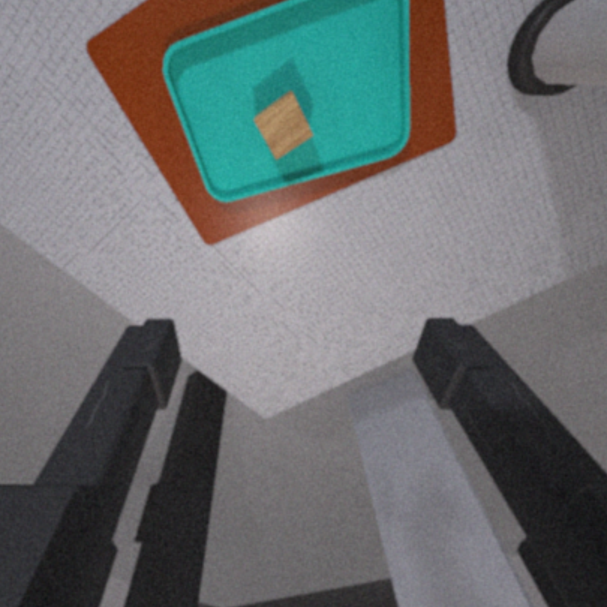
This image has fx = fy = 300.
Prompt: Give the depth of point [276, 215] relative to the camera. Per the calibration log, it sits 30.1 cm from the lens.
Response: 30.1 cm.

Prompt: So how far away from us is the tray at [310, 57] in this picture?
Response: 22.7 cm.

